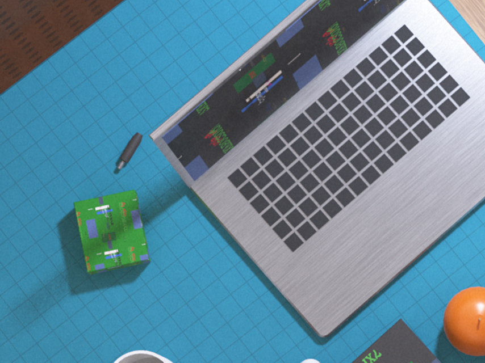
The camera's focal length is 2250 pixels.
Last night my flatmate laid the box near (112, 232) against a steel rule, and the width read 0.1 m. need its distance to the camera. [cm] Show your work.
True span ≈ 10.0 cm, as given
Edge pixels: (81, 238), (143, 225)
Apparent span = √((143 - 81)² + (238 - 225)²) = 63 px
Distance from the camera = focal length × true span / apparent span = 2250 × 10.0 / 63 = 357.1 cm
